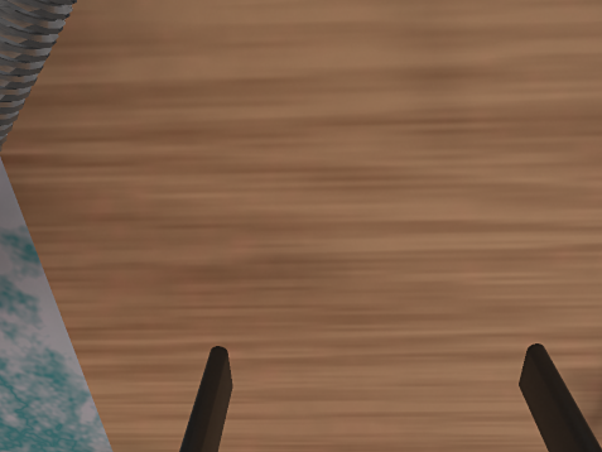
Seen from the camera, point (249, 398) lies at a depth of 17.4 cm.
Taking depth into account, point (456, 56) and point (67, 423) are 18.5 cm apart.
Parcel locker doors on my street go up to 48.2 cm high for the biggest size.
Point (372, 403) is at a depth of 17.1 cm.
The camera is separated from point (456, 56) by 11.3 cm.
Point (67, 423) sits 18.7 cm from the camera.
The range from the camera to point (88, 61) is 12.1 cm.
